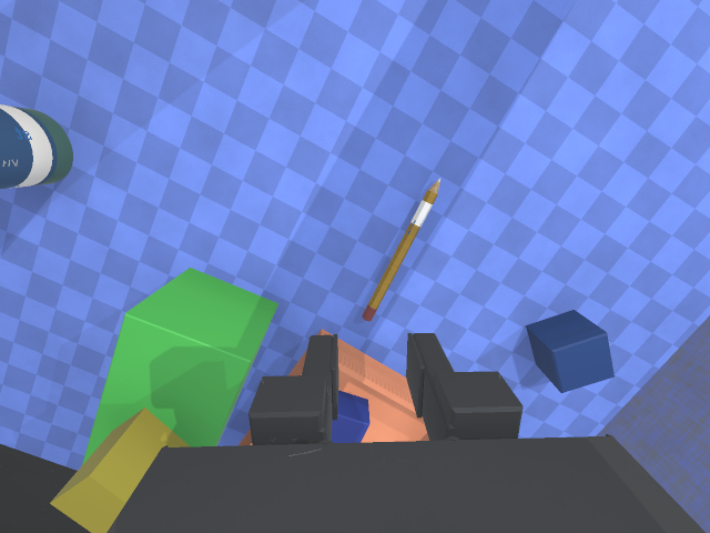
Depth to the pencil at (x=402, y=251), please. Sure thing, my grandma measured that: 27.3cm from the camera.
27.3cm
